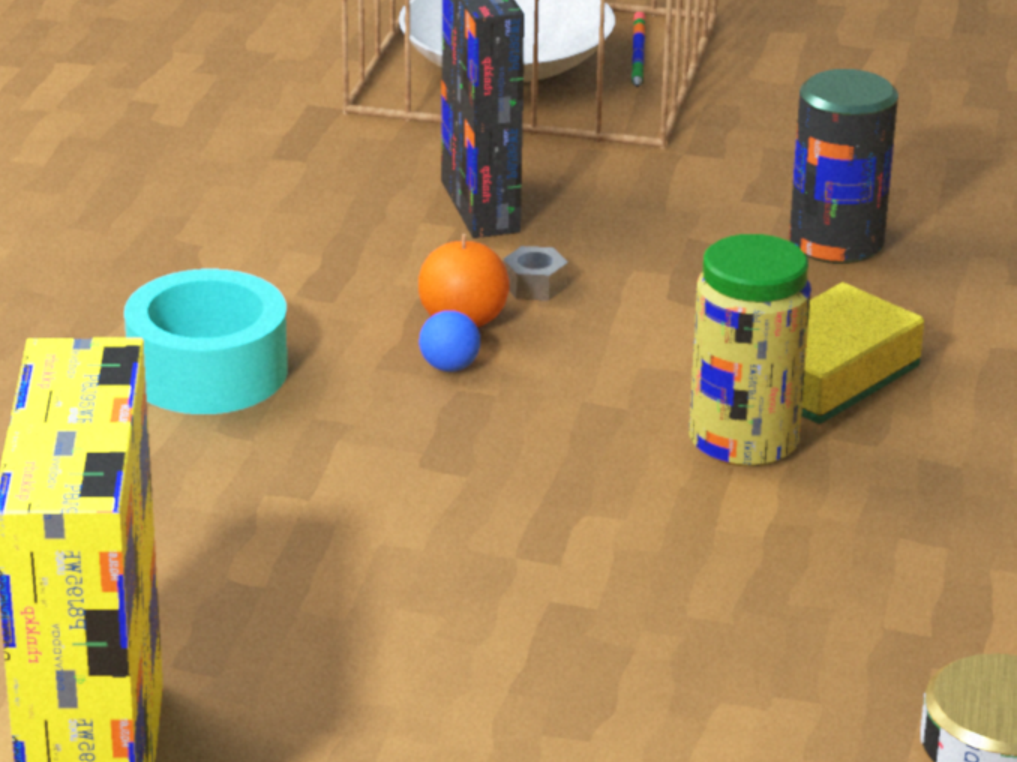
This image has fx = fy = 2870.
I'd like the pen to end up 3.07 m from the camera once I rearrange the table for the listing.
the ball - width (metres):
0.04
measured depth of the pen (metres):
2.28
